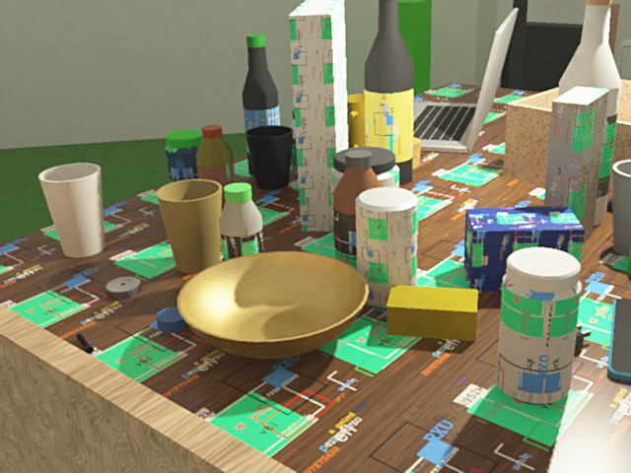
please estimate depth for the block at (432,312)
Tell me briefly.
The block at (432,312) sits about 72.2 cm away.
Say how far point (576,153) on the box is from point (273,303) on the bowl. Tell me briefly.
Roughly 39.1 cm.
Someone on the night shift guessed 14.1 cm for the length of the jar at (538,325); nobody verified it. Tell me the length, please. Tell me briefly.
Around 13.4 cm, longest side.
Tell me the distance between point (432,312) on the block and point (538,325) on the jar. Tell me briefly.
14.8 cm
